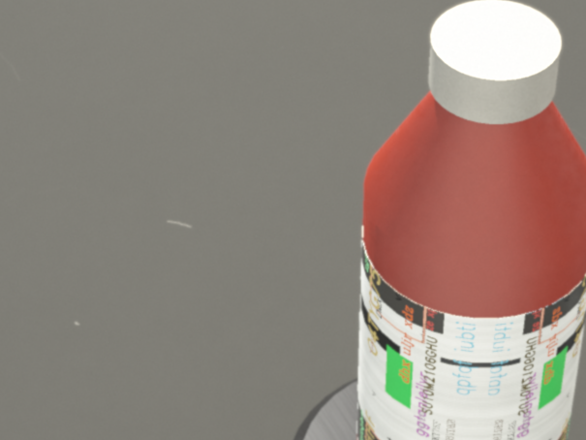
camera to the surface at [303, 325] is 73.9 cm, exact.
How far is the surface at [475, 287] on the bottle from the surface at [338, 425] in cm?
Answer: 12.8 cm
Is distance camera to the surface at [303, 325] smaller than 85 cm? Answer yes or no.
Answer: Yes
